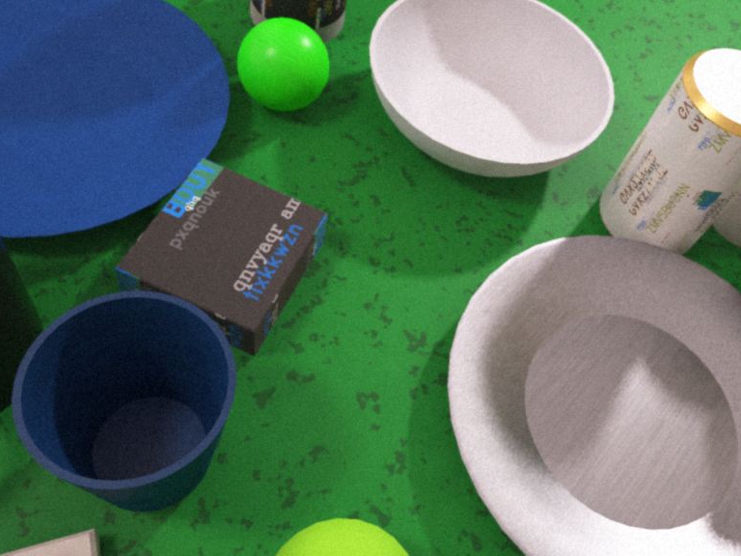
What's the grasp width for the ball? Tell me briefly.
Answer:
Roughly 5.5 centimeters.
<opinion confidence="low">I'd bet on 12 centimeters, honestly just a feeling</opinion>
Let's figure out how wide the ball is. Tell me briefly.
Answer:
Probably around 5.5 centimeters.
